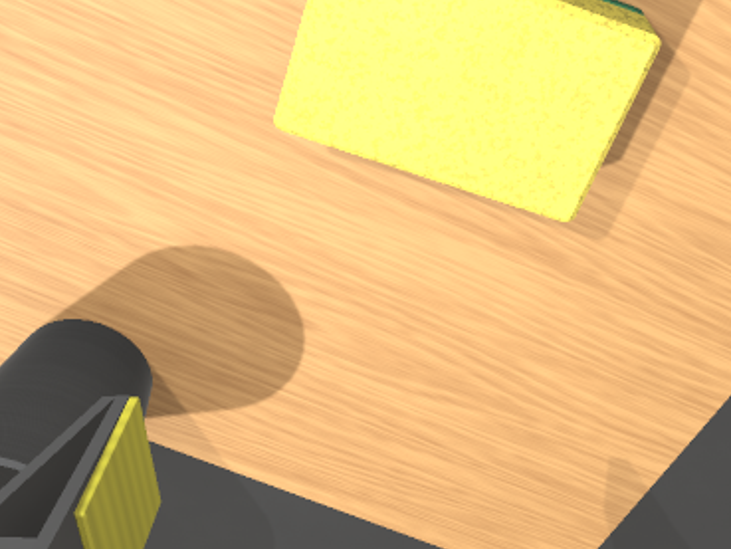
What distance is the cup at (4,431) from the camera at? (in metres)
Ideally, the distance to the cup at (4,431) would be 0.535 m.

0.259

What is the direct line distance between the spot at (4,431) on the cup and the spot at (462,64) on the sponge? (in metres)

0.16

